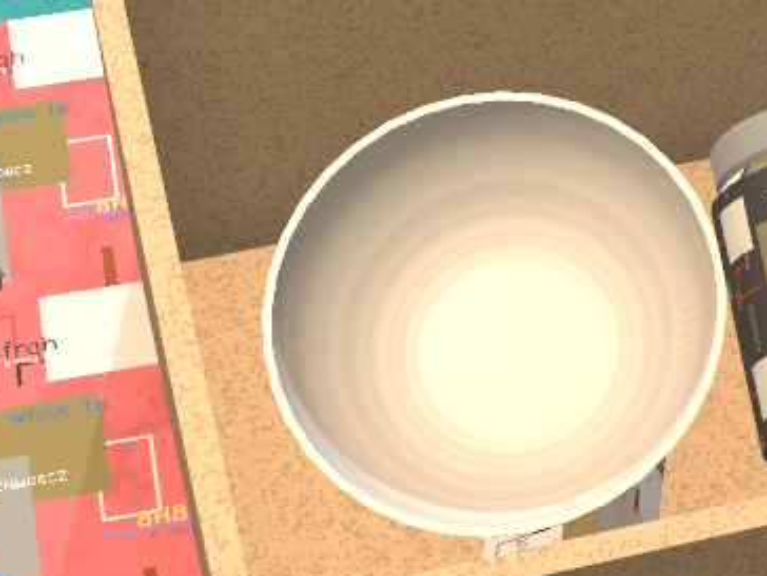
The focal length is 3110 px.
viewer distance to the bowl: 107.4 cm
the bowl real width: 15.4 cm
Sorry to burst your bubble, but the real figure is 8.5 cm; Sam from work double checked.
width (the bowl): 8.5 cm
